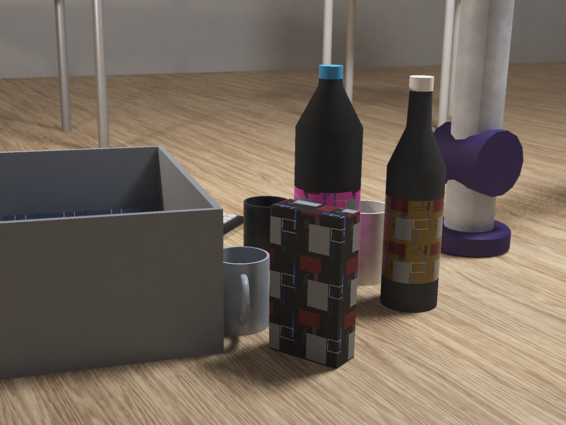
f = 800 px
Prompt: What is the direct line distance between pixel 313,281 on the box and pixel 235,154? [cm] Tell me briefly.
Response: 124cm

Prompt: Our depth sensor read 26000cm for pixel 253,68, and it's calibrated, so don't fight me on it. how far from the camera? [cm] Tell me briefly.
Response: That 26000cm doesn't fit this picture. I'd estimate 452cm.

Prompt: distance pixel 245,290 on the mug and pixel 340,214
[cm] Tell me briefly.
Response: Roughly 15cm.

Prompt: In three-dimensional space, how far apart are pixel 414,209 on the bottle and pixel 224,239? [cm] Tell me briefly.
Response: That's roughly 43cm.

